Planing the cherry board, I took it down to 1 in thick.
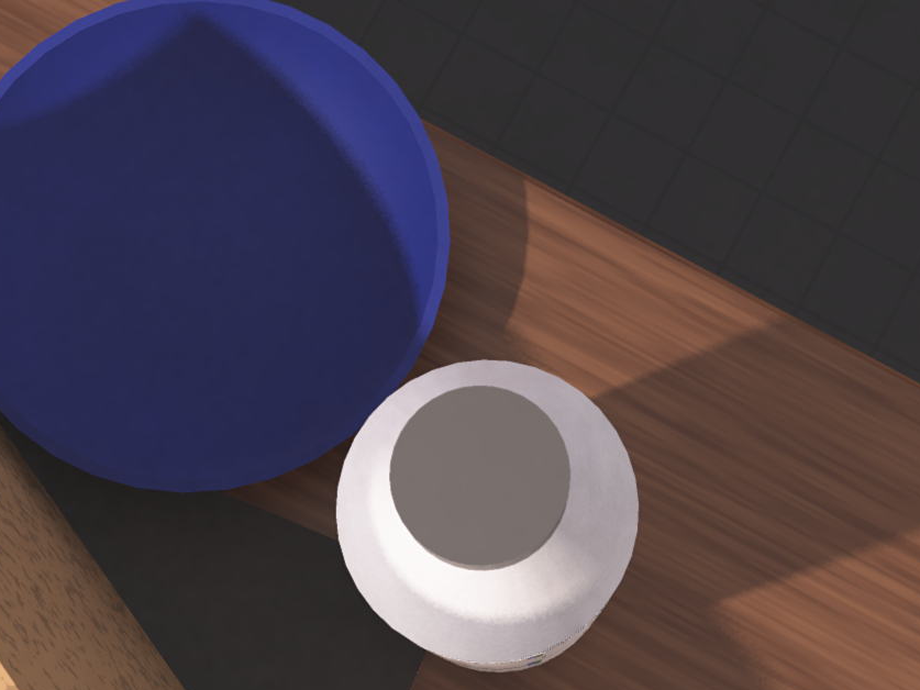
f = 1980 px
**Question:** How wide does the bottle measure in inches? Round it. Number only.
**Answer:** 2

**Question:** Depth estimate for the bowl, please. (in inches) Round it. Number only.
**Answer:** 20

